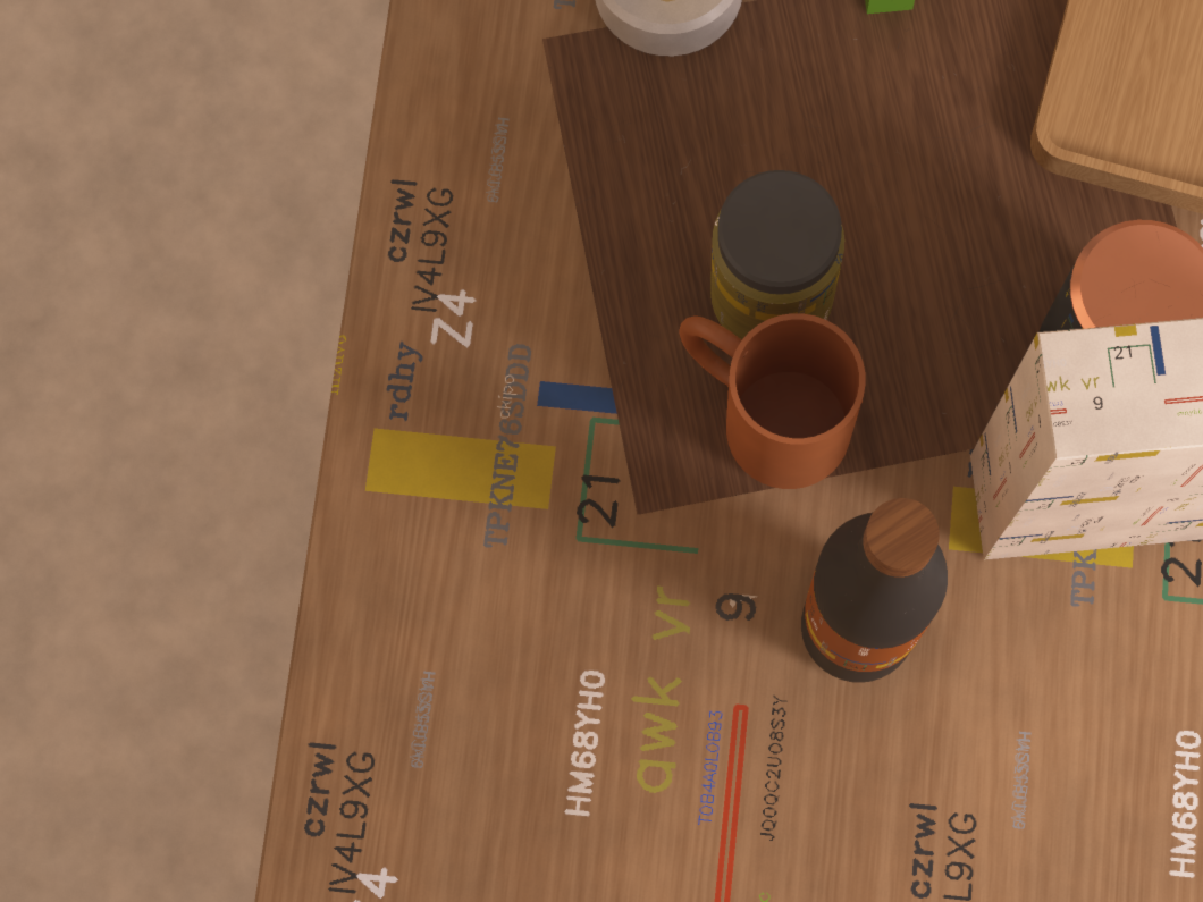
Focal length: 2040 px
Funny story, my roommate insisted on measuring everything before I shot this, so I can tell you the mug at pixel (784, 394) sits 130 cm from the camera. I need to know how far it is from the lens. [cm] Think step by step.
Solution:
Depth ~ 130.0 cm (from the question)
So the depth is 130.0 cm.
